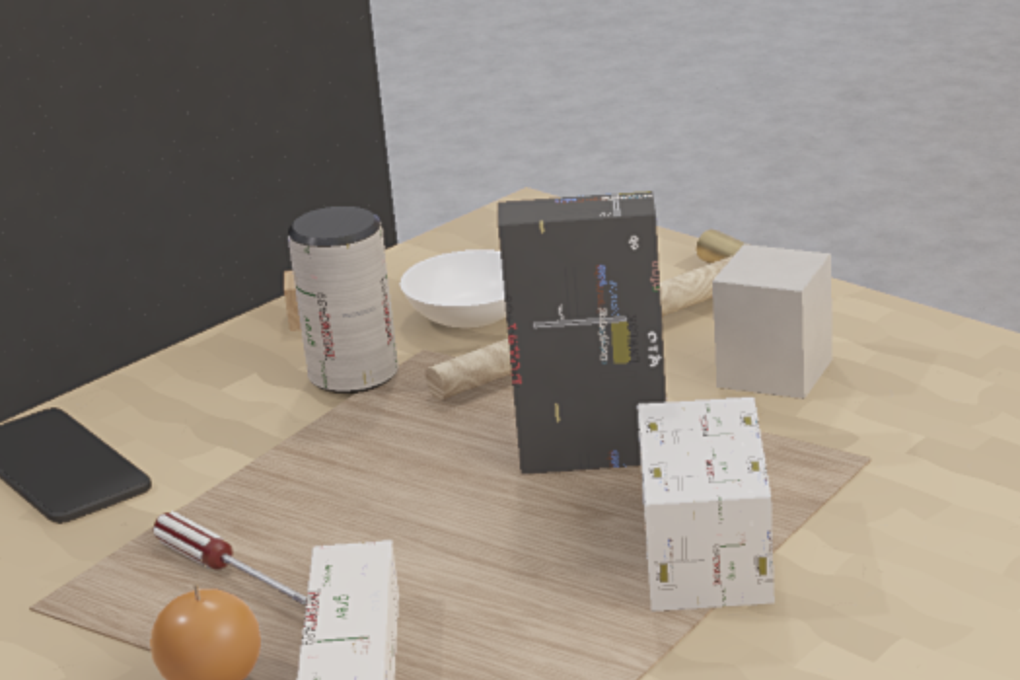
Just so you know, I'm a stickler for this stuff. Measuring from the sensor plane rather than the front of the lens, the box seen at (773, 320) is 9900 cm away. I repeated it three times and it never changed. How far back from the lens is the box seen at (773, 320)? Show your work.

9900 cm can't be right, so I'll go by the picture.
Physical span: about 8.4 cm
Endpoints: (715, 321), (830, 321)
Apparent span = 830 - 715 = 115 px
Focal length: about 2240 px
Depth = focal length * physical span / apparent span = 2240 * 8.4 / 115 = 163.6 cm
